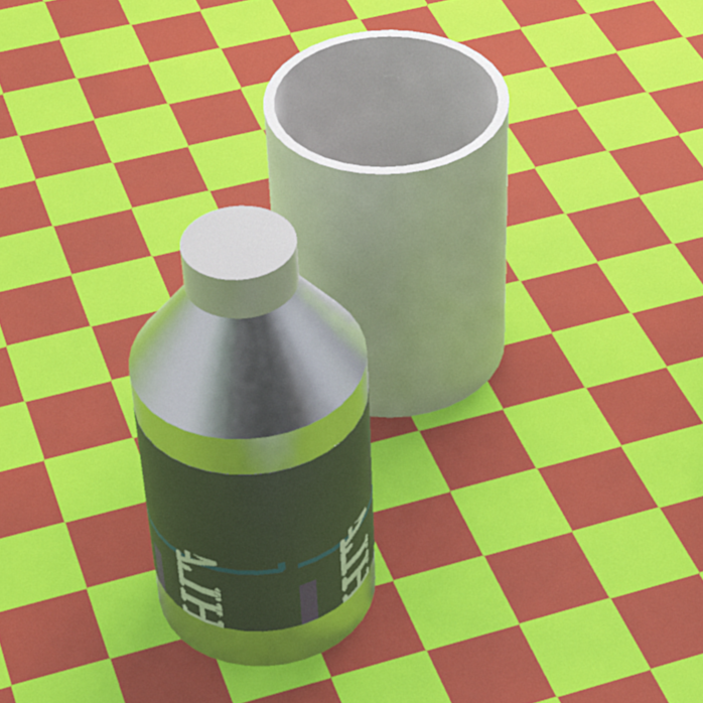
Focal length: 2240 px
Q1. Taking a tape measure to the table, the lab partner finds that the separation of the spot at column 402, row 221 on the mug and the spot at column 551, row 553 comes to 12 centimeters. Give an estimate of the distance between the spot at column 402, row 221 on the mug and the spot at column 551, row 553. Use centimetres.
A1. 12 centimeters

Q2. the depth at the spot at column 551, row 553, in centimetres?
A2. Approximately 73.8 centimeters

